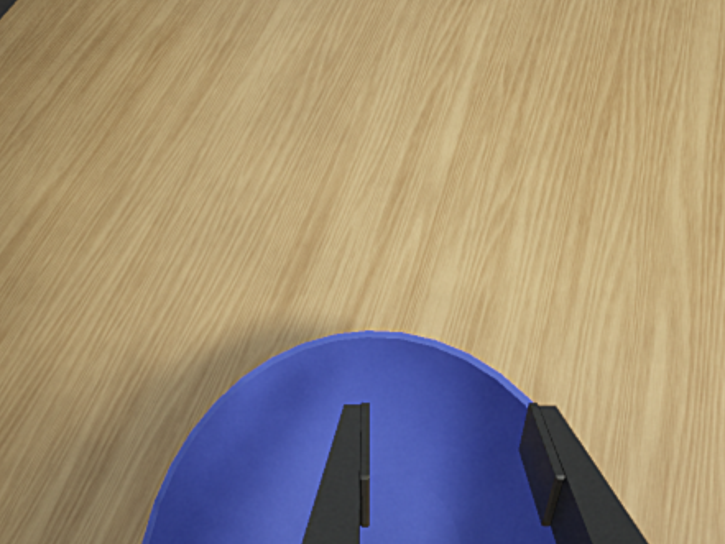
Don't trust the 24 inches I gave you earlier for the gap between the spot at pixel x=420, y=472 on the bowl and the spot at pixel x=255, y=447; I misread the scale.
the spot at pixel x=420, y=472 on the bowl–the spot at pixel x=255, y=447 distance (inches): 3.1
